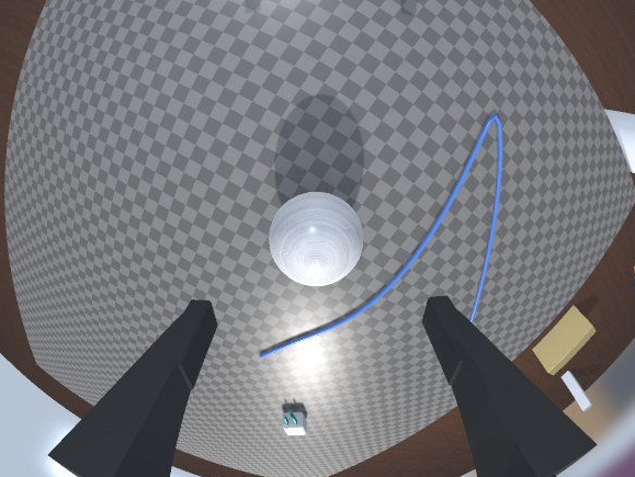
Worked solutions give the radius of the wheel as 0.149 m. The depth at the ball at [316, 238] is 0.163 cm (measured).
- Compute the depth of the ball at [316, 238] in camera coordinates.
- I think there's been a mix-up: it looks like 0.163 m, not 0.163 cm.
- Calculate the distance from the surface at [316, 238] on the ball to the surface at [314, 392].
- Close to 0.26 m.
